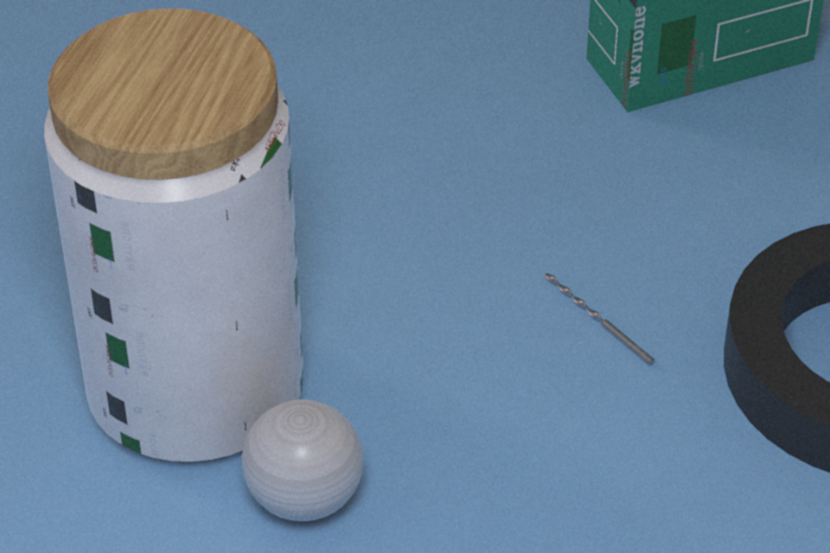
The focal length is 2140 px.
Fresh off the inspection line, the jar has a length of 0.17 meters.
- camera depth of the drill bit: 0.86 meters
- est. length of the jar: 0.17 meters
